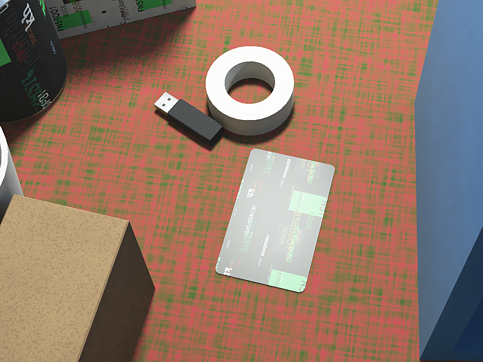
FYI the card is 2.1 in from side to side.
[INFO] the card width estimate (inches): 2.1
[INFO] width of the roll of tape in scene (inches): 2.1
